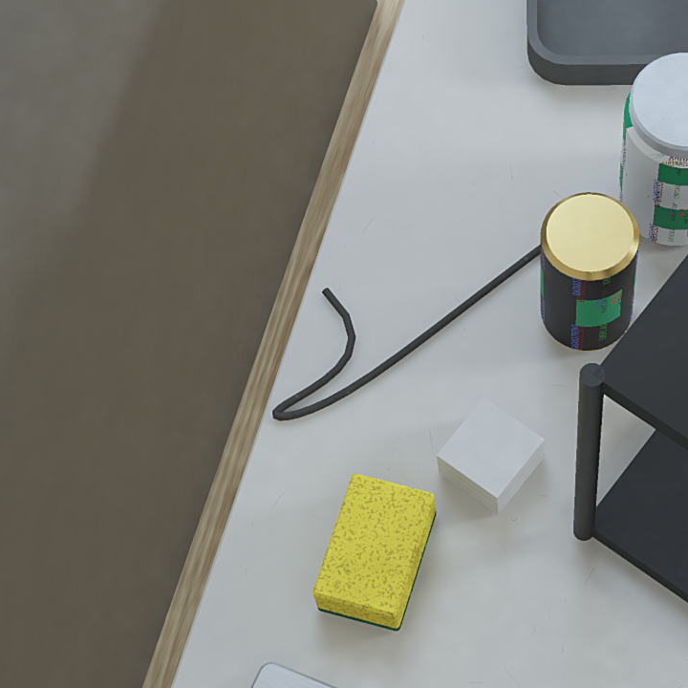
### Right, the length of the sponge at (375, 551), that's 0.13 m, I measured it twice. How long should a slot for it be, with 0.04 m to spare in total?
0.17 m

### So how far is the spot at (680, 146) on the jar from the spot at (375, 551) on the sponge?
around 0.46 m

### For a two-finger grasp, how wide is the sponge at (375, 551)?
around 0.09 m

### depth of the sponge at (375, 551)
around 1.82 m

